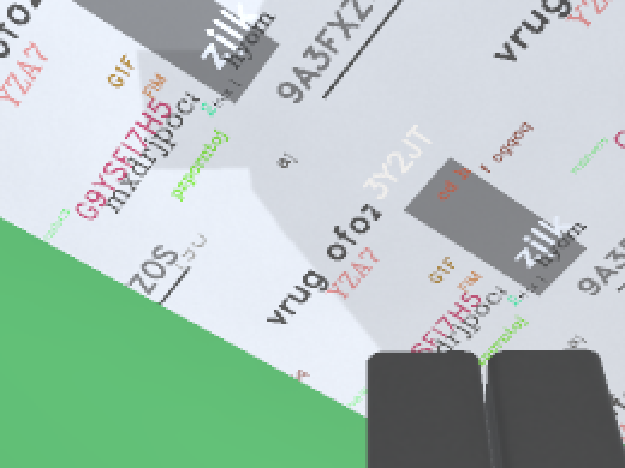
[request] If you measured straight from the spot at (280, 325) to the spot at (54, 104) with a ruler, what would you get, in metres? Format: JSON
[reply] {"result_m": 0.054}
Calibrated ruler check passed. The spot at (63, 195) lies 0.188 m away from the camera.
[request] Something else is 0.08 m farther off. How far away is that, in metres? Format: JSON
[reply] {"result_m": 0.268}
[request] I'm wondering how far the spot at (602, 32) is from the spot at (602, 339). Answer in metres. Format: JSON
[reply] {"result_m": 0.059}
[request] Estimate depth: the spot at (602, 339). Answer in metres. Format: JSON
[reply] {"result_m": 0.2}
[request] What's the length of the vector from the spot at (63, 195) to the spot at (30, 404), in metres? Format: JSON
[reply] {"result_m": 0.069}
